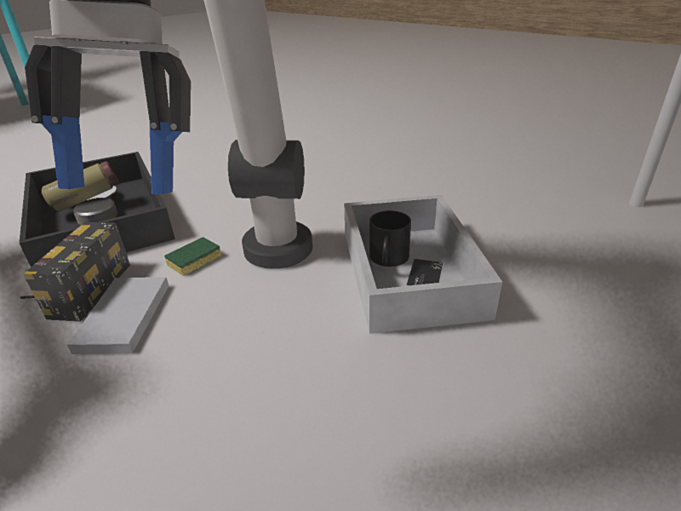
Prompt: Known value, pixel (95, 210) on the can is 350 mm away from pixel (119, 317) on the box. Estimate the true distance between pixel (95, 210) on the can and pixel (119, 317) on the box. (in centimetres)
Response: According to the information above, 35 cm.

